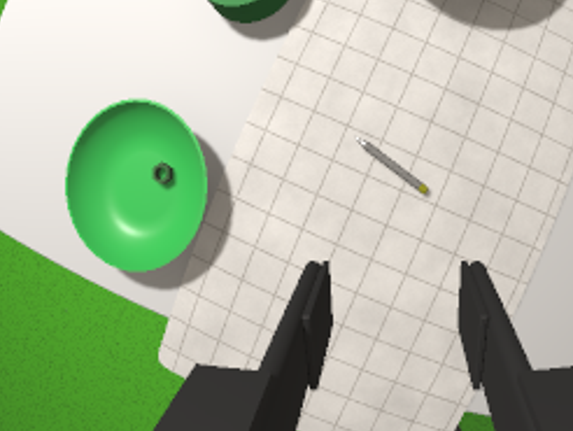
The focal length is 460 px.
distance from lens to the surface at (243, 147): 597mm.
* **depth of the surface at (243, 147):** 597mm
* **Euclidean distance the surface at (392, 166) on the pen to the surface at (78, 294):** 1675mm
